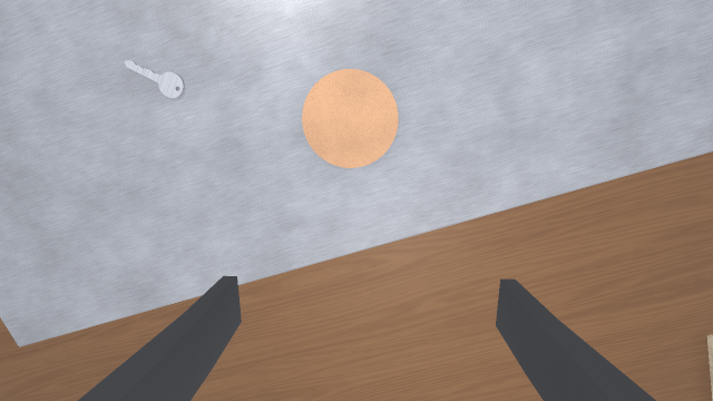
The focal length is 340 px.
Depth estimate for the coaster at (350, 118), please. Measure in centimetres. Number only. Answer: 31
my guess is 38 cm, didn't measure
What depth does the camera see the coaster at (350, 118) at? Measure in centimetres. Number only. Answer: 31
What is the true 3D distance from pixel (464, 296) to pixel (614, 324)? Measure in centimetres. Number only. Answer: 50
